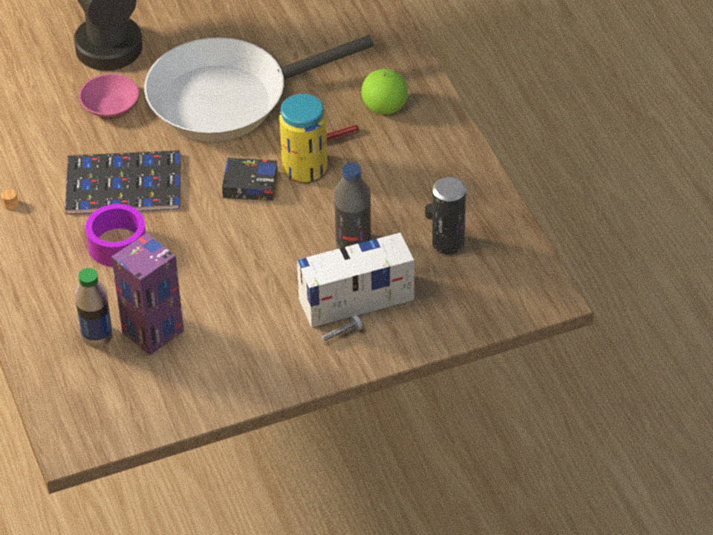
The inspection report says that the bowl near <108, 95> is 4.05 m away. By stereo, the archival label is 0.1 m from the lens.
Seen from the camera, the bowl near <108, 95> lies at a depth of 4.05 m.
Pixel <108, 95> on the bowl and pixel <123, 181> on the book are 0.22 m apart.
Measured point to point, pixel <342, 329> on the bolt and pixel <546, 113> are 1.55 m apart.
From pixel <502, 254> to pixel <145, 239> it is 0.6 m.
